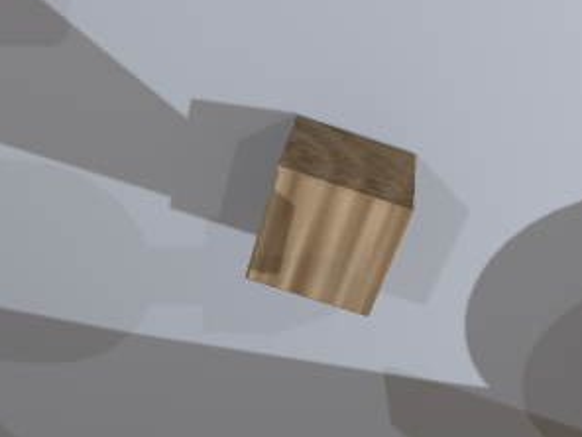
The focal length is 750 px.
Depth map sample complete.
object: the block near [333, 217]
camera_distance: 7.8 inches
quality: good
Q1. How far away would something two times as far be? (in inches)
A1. Going by the figure you gave, it's 15.6 inches.

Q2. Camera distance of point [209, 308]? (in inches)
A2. That's 10.5 inches.

